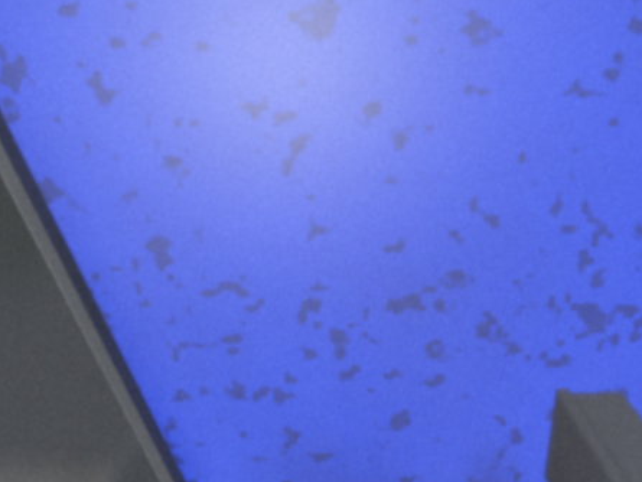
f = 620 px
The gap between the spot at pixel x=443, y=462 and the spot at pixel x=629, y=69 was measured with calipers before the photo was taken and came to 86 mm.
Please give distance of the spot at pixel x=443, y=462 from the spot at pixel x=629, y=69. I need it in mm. 86
